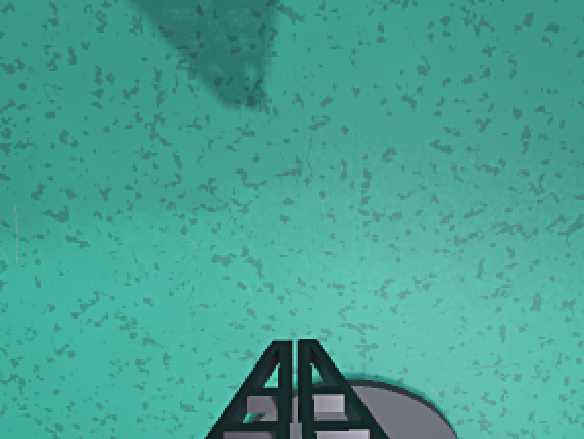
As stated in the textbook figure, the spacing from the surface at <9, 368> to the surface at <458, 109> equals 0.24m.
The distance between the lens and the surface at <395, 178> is 0.22m.
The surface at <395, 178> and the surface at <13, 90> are 0.16m apart.
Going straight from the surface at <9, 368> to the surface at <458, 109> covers 0.24m.
